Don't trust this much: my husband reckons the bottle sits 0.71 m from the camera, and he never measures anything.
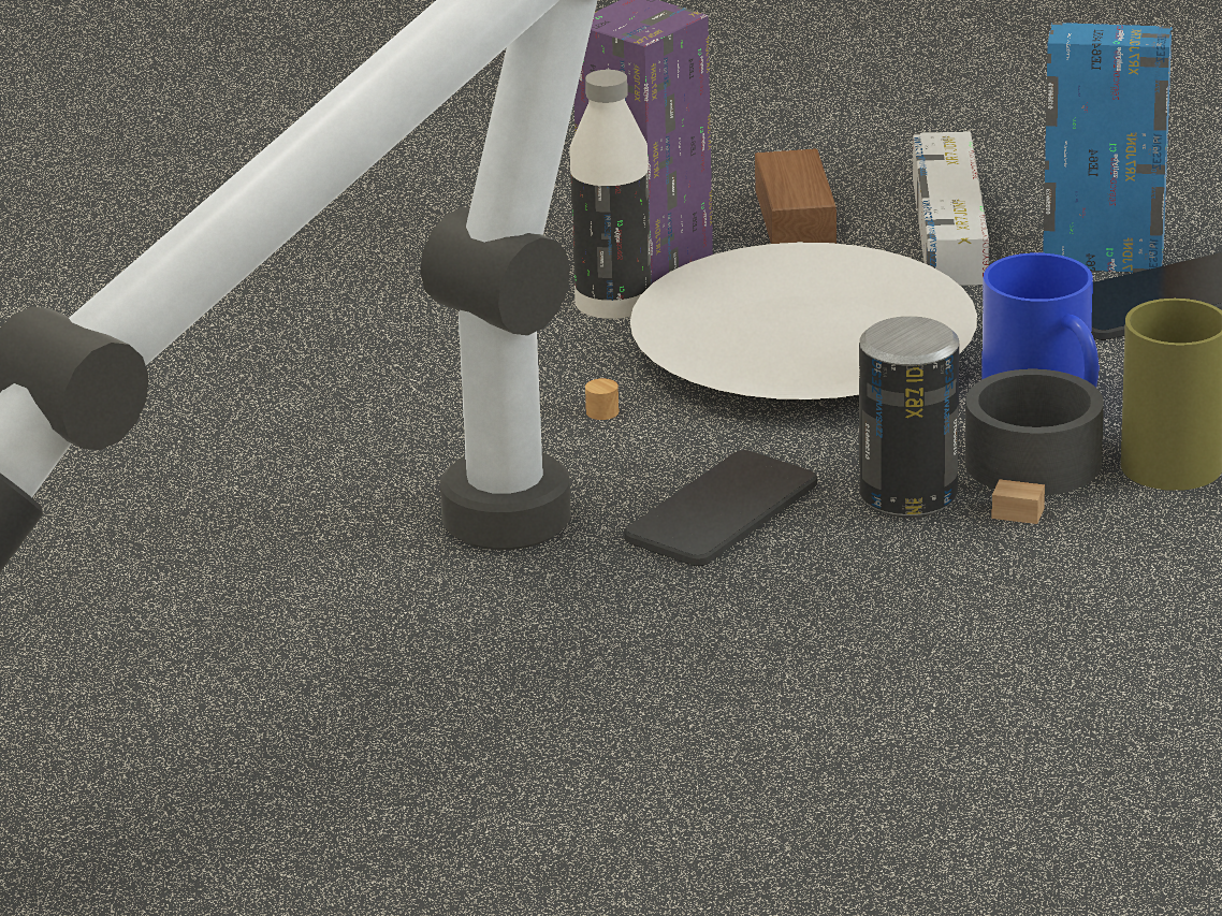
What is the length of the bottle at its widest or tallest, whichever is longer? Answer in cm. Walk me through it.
Depth ≈ 311.5 cm
Edge pixels: (606, 70), (613, 318)
Apparent size = √((613 − 606)² + (318 − 70)²) = 248 px
Focal length ≈ 4290 px
Physical size = depth × apparent size ÷ focal length = 311.5 × 248 ÷ 4290 = 18.0 cm
